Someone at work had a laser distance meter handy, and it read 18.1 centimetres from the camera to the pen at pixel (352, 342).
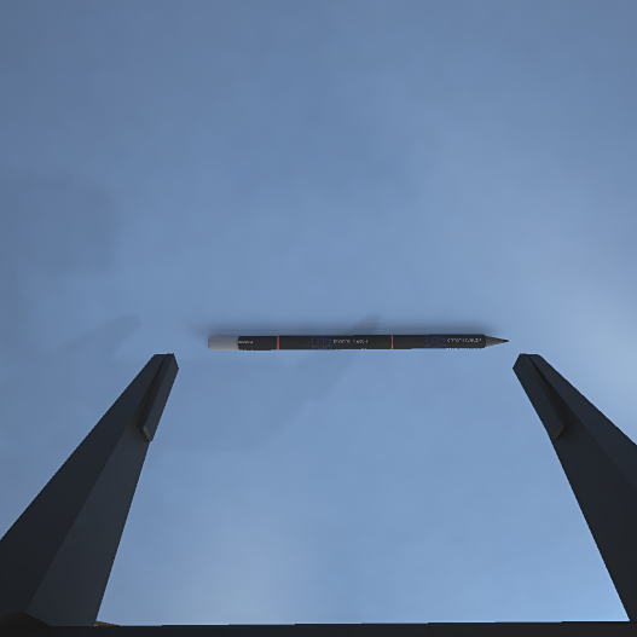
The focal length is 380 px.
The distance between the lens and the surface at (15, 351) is 18.9 centimetres.
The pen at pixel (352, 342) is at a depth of 18.1 centimetres.
